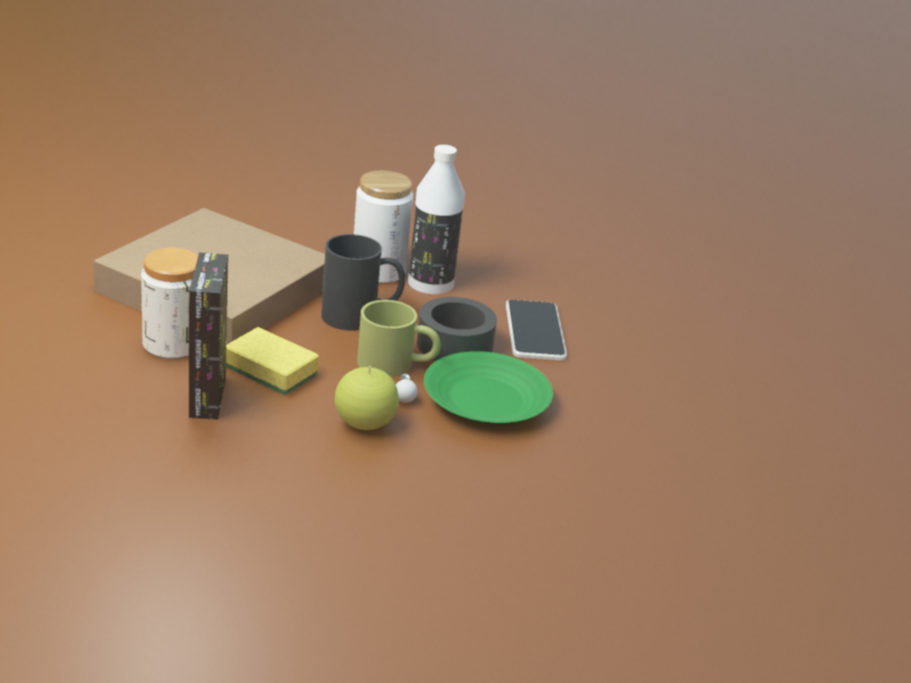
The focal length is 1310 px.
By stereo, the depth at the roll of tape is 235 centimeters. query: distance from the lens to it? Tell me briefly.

According to the information above, 235 centimeters.

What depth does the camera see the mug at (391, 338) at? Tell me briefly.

217 centimeters from the camera.

